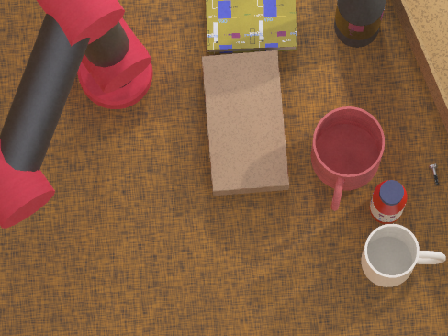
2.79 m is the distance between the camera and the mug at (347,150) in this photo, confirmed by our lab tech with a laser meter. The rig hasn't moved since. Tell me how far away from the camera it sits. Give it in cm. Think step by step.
Distance from the camera = 279.0 cm (from the question)
So the depth is 279.0 cm.
